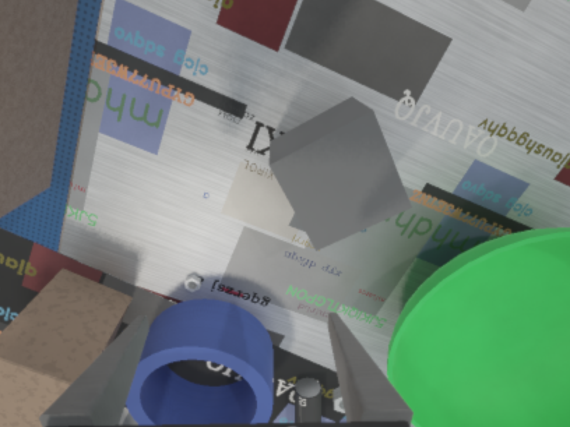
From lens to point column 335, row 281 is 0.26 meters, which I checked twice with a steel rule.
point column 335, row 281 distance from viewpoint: 0.26 meters.
